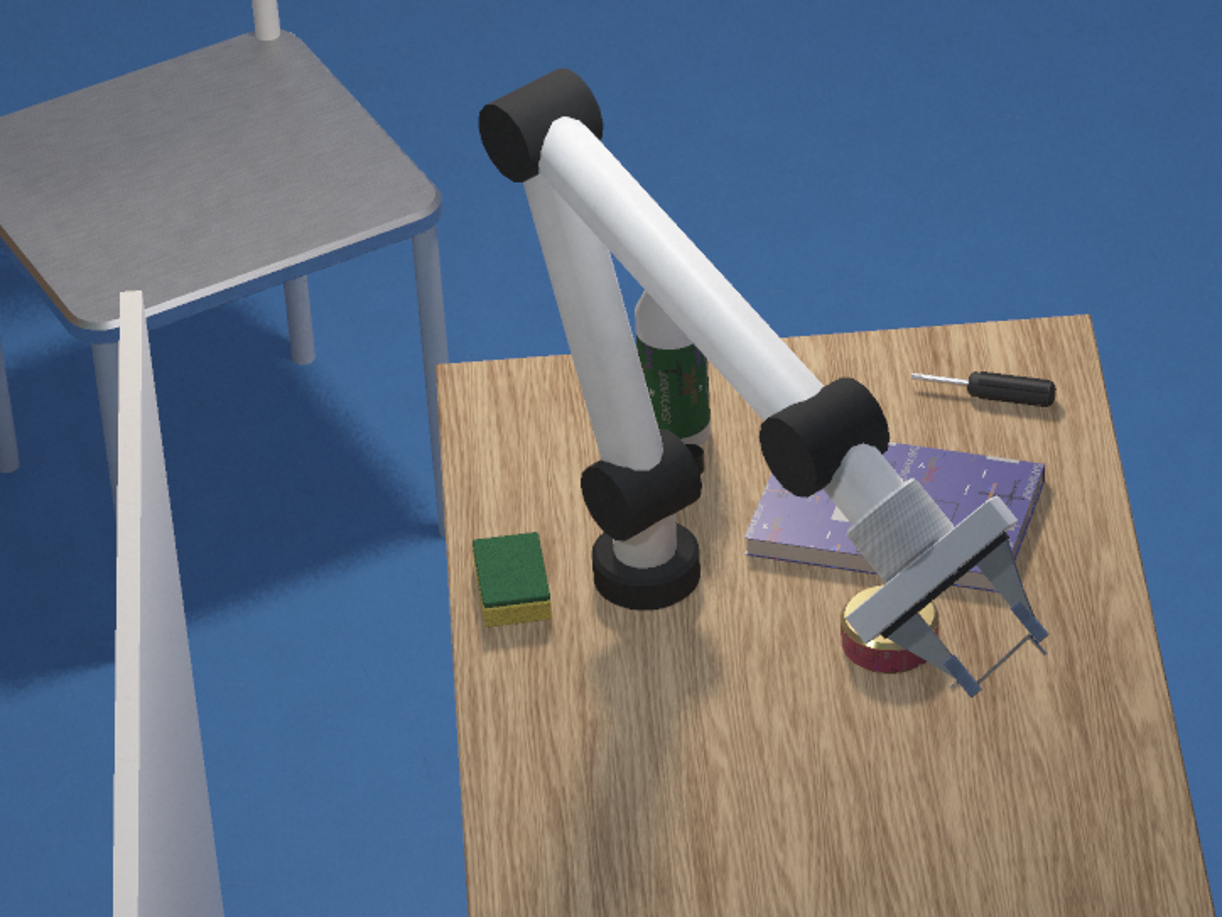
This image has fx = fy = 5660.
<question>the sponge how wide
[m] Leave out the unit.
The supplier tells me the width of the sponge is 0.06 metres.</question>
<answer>0.06</answer>
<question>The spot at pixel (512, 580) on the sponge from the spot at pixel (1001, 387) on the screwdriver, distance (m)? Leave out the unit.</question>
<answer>0.52</answer>
